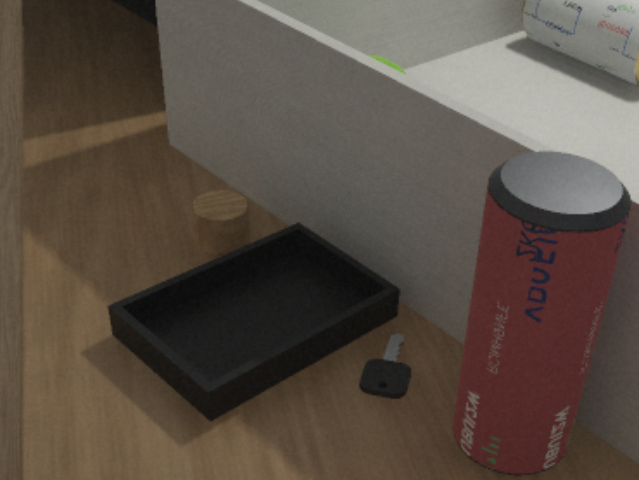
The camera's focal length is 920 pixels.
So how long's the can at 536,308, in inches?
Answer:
5.4 inches.
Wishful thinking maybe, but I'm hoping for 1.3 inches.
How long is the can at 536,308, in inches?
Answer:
5.4 inches.
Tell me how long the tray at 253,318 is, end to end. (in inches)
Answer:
4.7 inches.
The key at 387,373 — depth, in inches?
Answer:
17.3 inches.
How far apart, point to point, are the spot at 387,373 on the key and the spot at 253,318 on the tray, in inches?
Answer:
3.1 inches.
